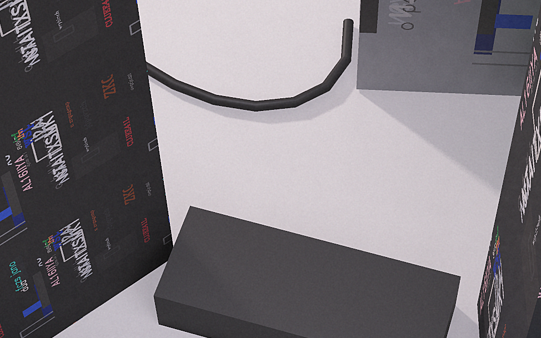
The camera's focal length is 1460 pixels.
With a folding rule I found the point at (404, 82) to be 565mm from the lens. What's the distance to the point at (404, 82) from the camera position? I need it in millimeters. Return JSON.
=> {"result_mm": 565}
